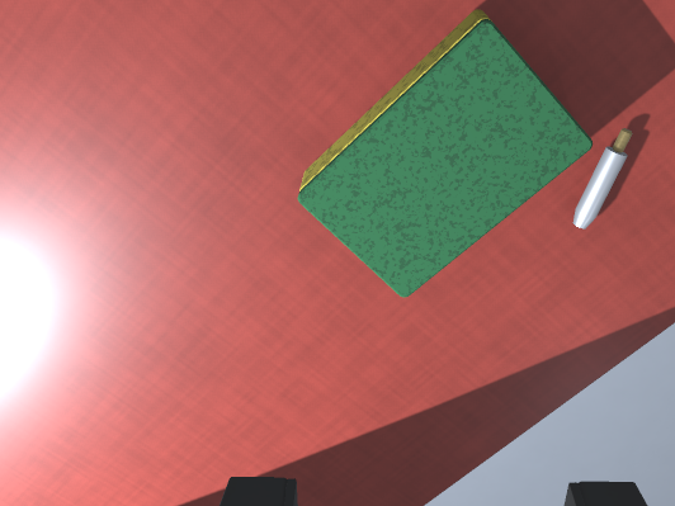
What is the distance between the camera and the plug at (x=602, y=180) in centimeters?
34.5 centimetres
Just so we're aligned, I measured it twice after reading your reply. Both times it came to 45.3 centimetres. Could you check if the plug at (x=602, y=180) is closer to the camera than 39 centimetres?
No
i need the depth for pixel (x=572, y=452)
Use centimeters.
197.2 centimetres
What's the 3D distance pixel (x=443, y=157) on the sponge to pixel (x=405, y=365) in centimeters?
18.5 centimetres
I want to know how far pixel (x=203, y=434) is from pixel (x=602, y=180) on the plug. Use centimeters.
35.7 centimetres
